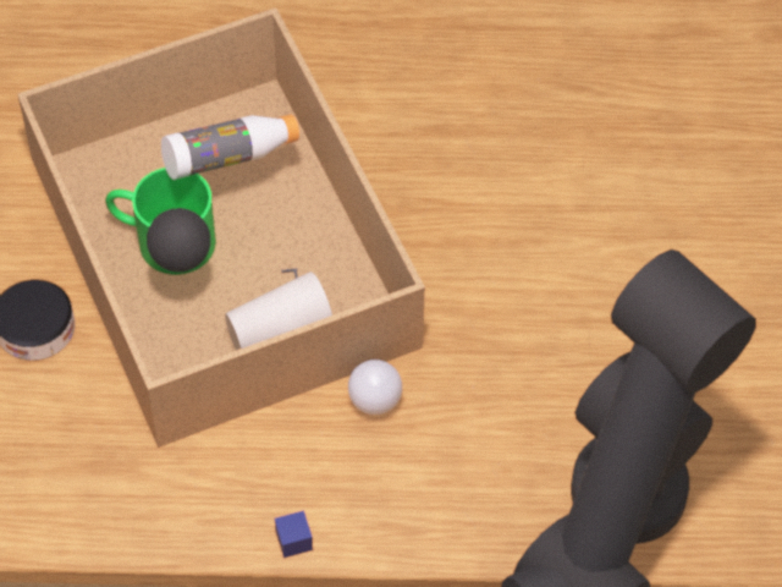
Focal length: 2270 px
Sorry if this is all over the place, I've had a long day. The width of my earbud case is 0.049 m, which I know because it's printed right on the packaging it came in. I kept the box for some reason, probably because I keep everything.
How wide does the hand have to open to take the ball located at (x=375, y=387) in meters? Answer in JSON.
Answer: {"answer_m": 0.06}
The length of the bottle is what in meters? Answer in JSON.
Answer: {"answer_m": 0.15}
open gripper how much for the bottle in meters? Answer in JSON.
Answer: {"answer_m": 0.05}
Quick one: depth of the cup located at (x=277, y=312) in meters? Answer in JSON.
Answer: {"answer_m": 2.35}
